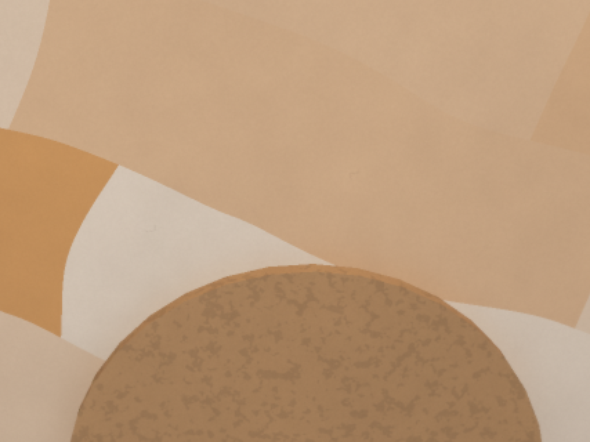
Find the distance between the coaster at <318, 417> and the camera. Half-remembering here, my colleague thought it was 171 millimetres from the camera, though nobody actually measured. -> 189 millimetres
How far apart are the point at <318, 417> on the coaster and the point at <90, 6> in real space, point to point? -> 95 millimetres
